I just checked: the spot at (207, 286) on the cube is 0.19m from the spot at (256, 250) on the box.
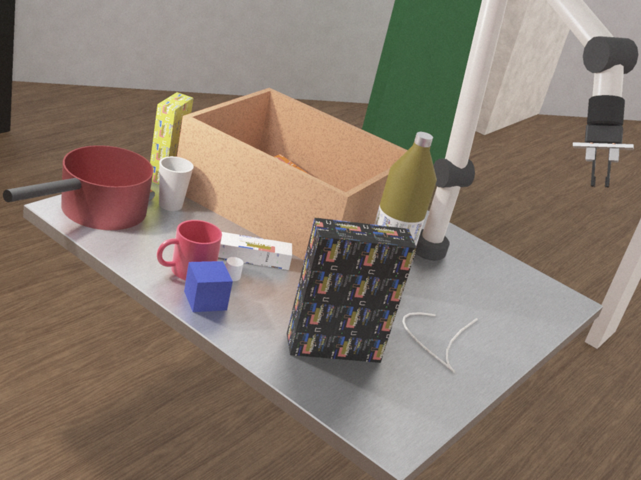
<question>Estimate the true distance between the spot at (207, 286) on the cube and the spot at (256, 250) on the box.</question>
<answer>0.19m</answer>
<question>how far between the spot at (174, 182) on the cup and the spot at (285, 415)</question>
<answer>0.85m</answer>
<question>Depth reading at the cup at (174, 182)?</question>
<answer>1.71m</answer>
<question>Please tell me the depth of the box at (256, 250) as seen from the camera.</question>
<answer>1.63m</answer>
